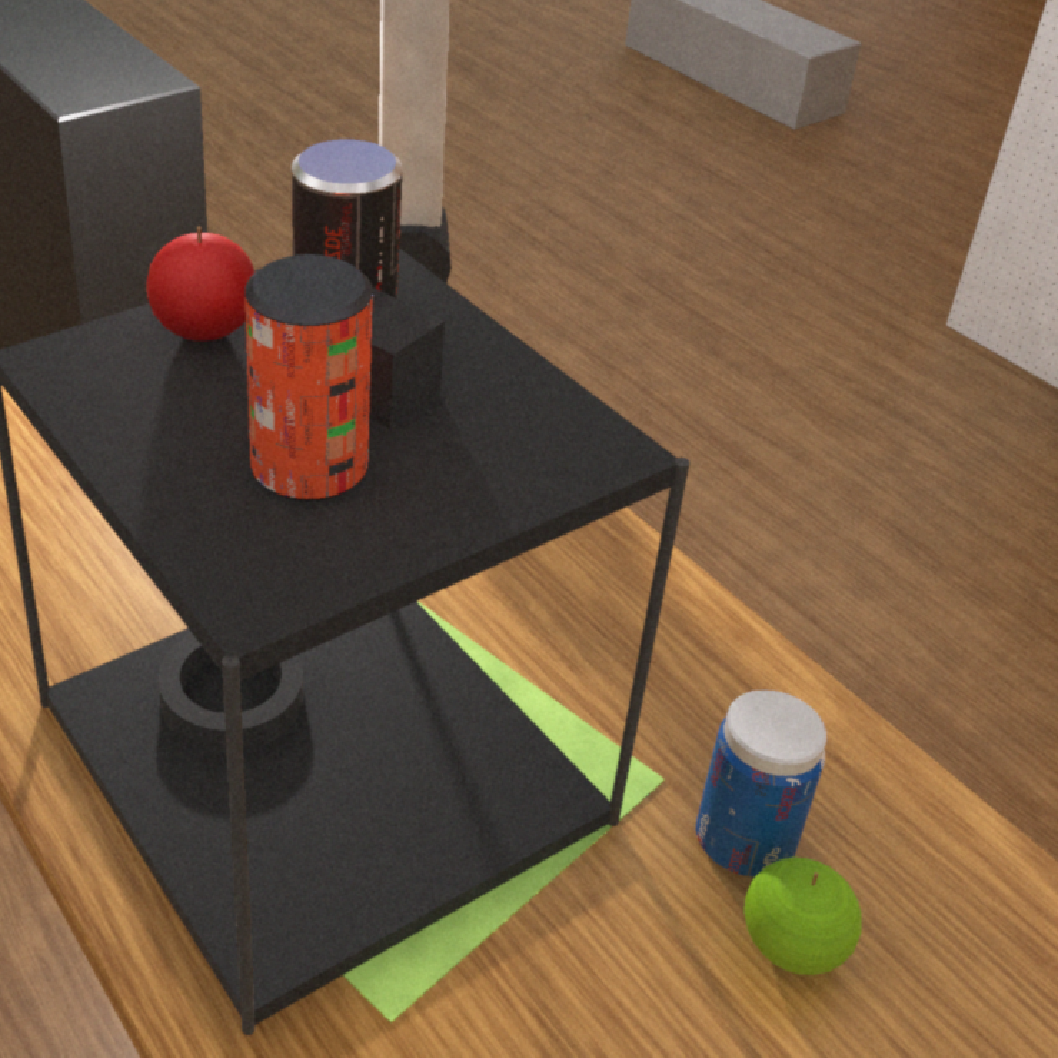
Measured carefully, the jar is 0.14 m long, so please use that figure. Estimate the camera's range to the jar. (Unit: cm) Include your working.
Real span ≈ 14.0 cm (given)
Edges: (734, 871), (787, 694)
Span in the image = √((787 − 734)² + (871 − 694)²) = 185 px
Focal length ≈ 1440 px
Distance from the camera = focal length × real span ÷ span in the image = 1440 × 14.0 ÷ 185 = 109.0 cm
